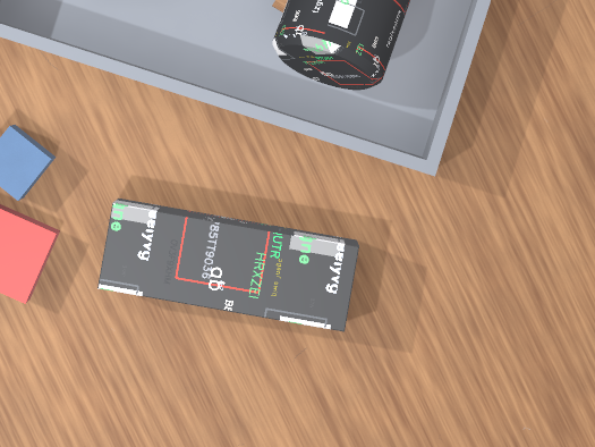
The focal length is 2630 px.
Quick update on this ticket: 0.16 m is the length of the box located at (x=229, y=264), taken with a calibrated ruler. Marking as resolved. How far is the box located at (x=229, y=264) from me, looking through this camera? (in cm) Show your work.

Actual span ≈ 16.0 cm, as given
Endpoints: (105, 242), (352, 286)
Span in the image = √((352 - 105)² + (286 - 242)²) = 251 px
Depth = focal length × actual span / span in the image = 2630 × 16.0 / 251 = 167.6 cm
